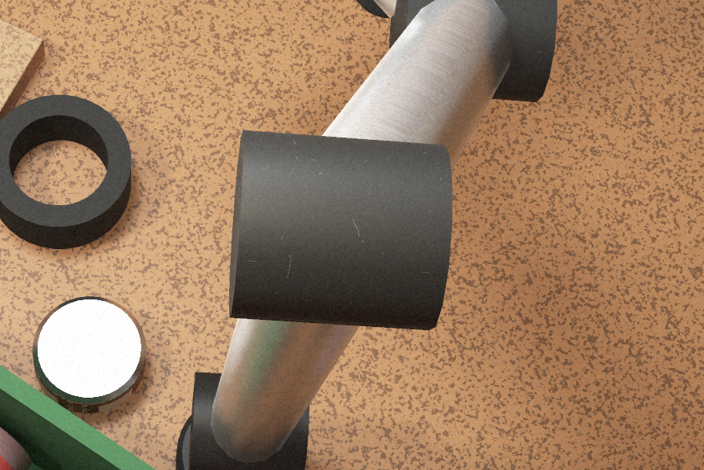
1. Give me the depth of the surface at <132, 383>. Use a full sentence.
In camera coordinates, the surface at <132, 383> has a depth of 1.32m.
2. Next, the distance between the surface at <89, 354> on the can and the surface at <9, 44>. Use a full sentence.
The surface at <89, 354> on the can and the surface at <9, 44> are 0.27m apart.
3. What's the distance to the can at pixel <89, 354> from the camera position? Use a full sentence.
The depth of the can at pixel <89, 354> is 1.32m.
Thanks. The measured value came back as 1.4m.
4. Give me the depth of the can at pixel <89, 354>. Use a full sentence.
The can at pixel <89, 354> is at a depth of 1.4m.
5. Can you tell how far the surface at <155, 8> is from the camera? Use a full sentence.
The depth of the surface at <155, 8> is 1.56m.
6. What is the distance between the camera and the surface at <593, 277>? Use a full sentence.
In camera coordinates, the surface at <593, 277> has a depth of 1.52m.
